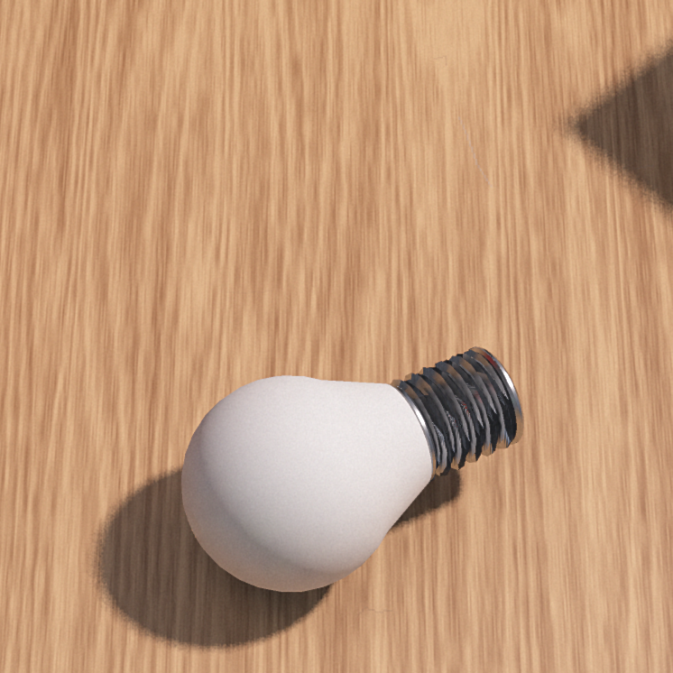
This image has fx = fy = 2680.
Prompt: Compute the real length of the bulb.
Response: 7.7 cm

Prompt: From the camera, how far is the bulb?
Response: 60.4 cm

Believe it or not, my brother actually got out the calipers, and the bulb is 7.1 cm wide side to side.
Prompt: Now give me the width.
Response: 7.1 cm

